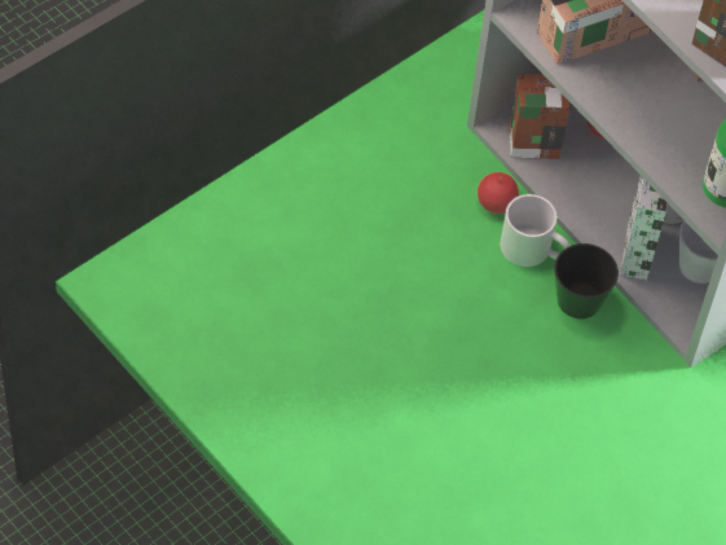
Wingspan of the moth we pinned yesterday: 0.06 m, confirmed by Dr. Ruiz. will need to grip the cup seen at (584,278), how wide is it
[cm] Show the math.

Depth ≈ 311.4 cm
Endpoints: (555, 280), (616, 280)
Size in the image = 616 - 555 = 61 px
Focal length ≈ 2220 px
Real size = depth * size in the image / focal length = 311.4 * 61 / 2220 = 8.6 cm
